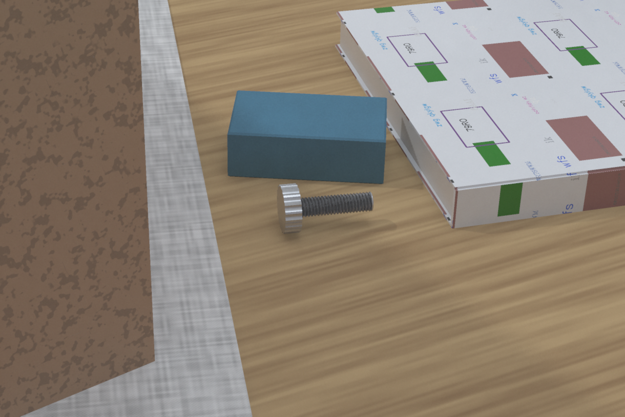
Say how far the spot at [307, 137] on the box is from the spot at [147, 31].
Roughly 15.8 cm.
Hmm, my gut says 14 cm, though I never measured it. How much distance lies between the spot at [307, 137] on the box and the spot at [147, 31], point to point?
15.8 cm or so.
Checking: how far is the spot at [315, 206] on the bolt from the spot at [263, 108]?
Around 6.5 cm.
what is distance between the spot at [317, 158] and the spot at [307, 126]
Roughly 1.4 cm.
